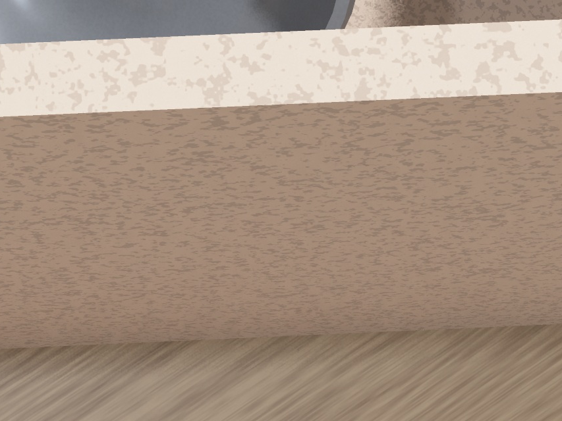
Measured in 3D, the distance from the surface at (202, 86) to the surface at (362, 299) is 6.6 inches.
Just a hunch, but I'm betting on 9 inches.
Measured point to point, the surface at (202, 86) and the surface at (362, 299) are 6.6 inches apart.
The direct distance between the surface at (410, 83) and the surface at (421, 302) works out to 6.8 inches.
